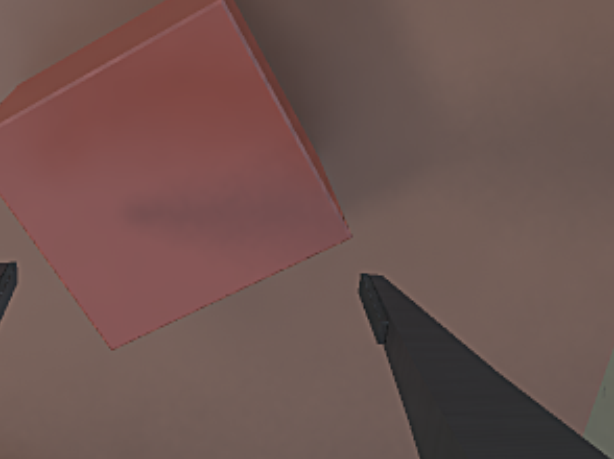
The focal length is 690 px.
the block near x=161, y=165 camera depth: 0.145 meters
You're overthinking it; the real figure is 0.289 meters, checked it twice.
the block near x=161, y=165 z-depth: 0.289 meters
